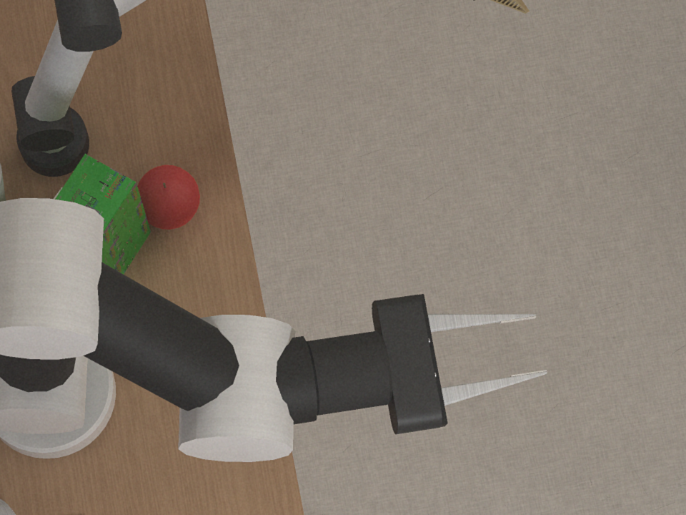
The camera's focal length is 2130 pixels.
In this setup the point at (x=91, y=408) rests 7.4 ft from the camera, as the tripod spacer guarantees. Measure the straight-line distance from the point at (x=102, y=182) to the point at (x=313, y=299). Going straight from the point at (x=102, y=182) to the point at (x=313, y=299) covers 3.7 ft.
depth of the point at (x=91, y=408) The point at (x=91, y=408) has a depth from the camera of 7.4 ft.
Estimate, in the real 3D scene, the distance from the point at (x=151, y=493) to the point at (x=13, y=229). Straight-line distance, the point at (x=151, y=493) to the point at (x=13, y=229): 1.6 ft.
